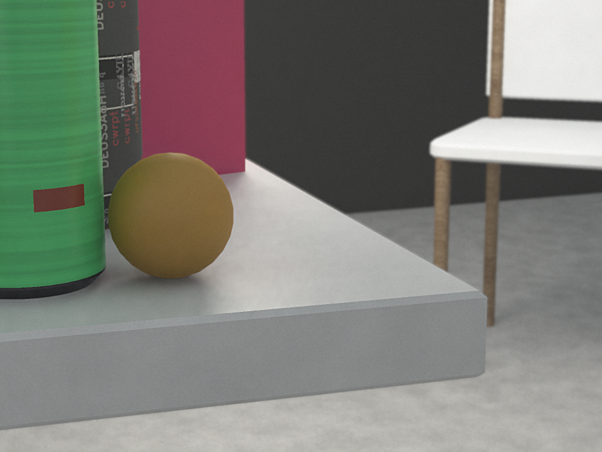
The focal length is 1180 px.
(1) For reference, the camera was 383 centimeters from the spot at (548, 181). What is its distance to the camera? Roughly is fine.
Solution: 383 centimeters
